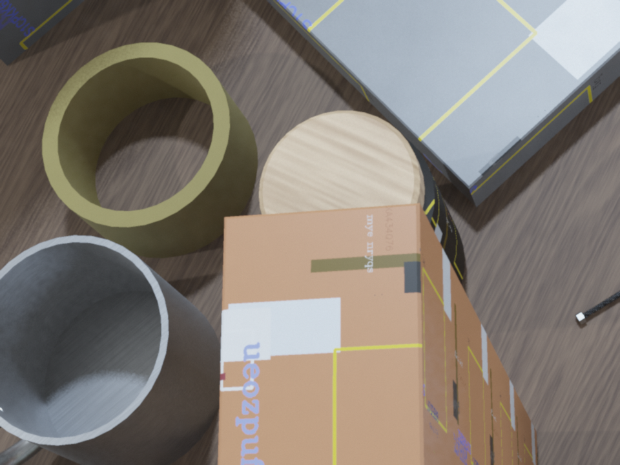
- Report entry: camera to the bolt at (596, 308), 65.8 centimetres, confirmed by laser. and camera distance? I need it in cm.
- 65.8 cm
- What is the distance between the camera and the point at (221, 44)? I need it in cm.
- 74.7 cm
